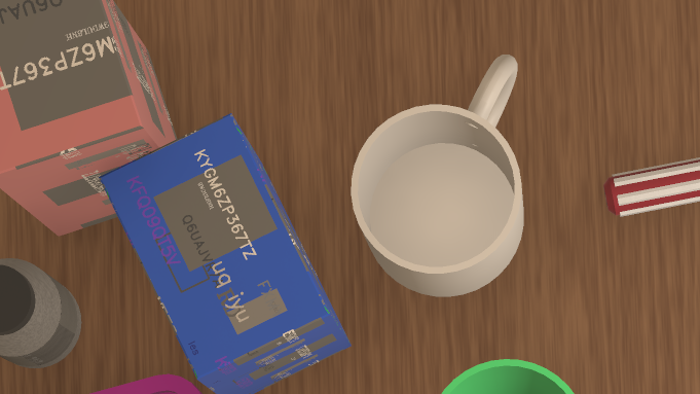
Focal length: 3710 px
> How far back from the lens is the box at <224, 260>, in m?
1.58 m.
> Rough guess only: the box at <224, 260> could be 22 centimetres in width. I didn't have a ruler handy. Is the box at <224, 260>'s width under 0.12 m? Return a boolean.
True
